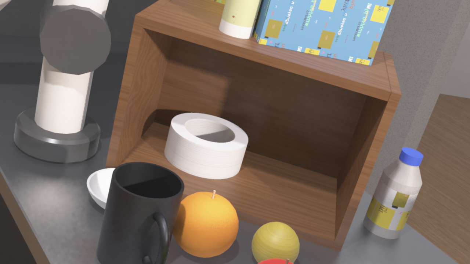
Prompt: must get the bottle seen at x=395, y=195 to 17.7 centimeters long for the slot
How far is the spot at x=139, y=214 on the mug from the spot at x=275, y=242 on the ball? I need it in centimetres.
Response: 17 centimeters

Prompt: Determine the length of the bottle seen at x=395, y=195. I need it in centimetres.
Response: 13.2 centimeters

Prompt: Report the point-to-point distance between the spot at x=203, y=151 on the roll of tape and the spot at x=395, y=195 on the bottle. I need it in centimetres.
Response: 26.9 centimeters

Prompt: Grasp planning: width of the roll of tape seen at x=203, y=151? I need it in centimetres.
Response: 11.2 centimeters

